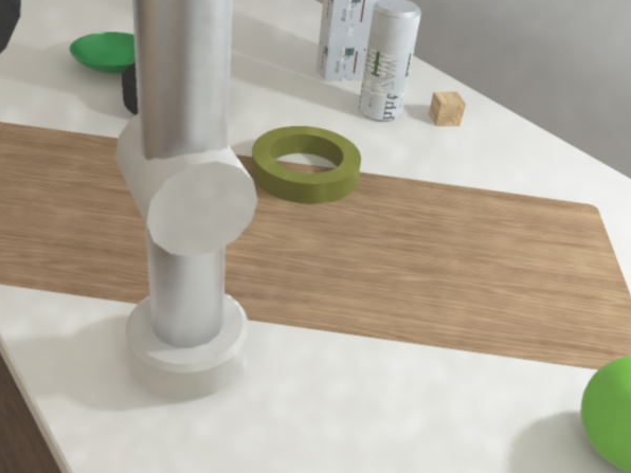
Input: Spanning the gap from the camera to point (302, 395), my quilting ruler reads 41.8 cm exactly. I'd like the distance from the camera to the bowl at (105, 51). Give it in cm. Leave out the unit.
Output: 75.2
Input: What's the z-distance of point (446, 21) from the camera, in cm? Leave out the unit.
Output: 94.7
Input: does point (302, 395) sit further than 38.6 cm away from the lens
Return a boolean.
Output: true
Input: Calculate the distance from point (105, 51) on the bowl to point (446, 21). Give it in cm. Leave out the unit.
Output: 45.9
